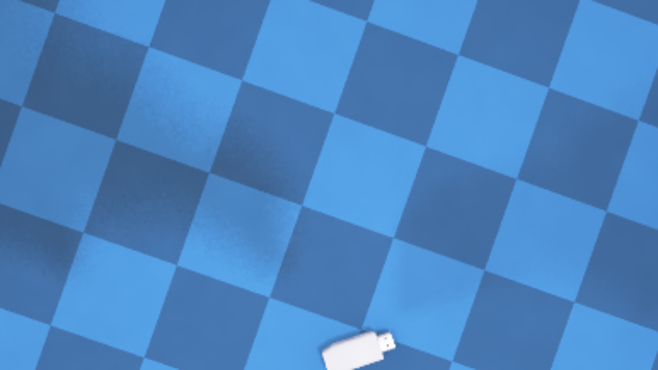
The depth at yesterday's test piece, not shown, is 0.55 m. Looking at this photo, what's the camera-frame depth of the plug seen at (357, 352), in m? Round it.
Approximately 0.31 m
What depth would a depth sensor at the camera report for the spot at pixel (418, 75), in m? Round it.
Approximately 0.33 m
